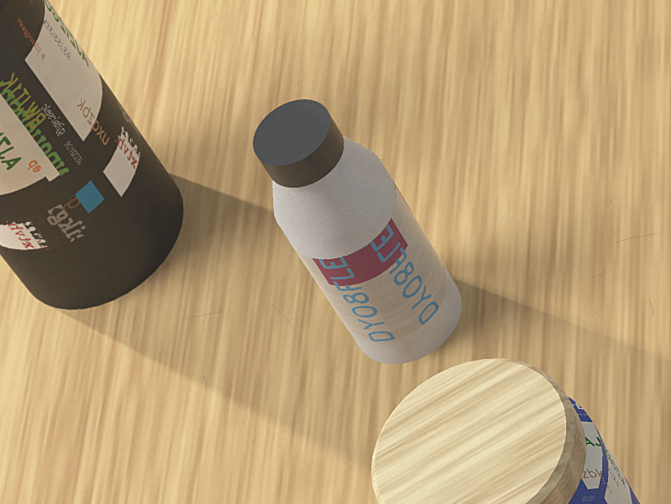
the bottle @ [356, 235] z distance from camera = 39 inches
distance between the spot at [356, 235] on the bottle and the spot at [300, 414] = 4 inches
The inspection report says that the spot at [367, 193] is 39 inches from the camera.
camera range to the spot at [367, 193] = 39 inches
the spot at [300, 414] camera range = 41 inches
